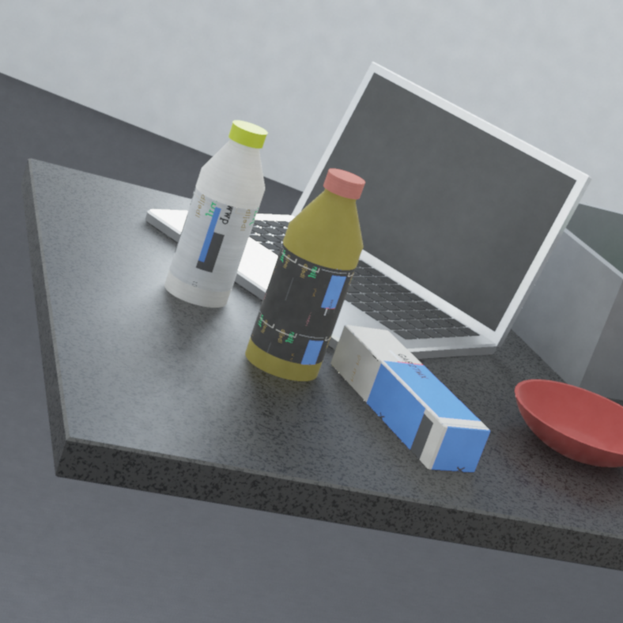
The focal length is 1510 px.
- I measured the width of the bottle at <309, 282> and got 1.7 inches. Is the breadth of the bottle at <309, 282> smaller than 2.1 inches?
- Yes
